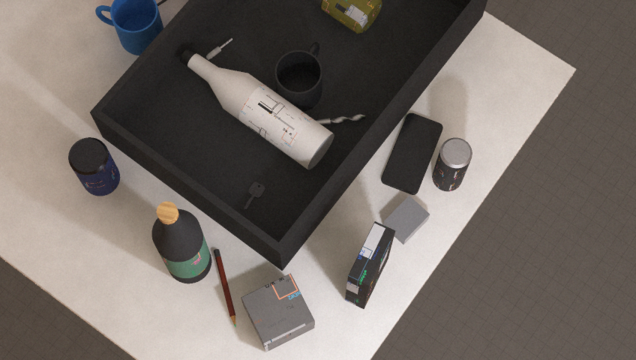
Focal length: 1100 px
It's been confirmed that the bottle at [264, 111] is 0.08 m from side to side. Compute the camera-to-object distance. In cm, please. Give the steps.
Actual size ≈ 8.0 cm (as stated)
Edge pixels: (241, 121), (266, 86)
Size in pixels = √((266 - 241)² + (121 - 86)²) = 43 px
Depth = focal length × actual size / size in pixels = 1100 × 8.0 / 43 = 204.7 cm
